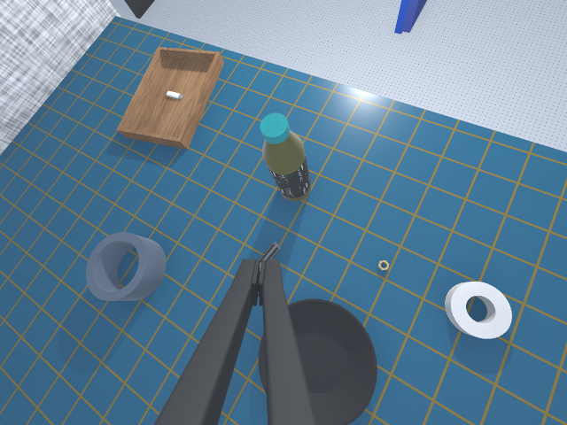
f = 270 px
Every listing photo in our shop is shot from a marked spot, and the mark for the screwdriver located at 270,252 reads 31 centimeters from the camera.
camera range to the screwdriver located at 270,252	31 centimeters.
